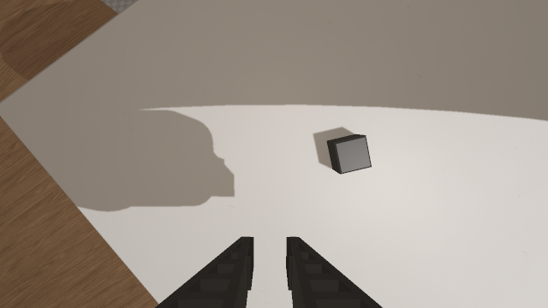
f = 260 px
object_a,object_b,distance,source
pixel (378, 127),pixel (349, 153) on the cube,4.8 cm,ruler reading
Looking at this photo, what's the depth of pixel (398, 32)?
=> Depth: 22.4 cm.
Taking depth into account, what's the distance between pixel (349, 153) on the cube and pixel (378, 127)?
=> Using the given value, 4.8 cm.
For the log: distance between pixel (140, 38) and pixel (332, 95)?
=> Straight line: 17.1 cm.
